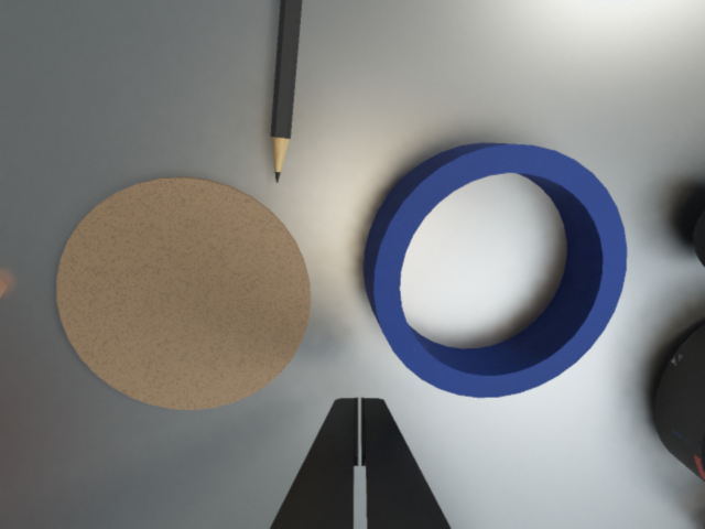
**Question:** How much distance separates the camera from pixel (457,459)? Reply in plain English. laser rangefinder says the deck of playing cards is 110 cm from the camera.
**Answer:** It's about 22.1 cm away.

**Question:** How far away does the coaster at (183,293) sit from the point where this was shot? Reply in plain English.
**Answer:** Roughly 18 cm.

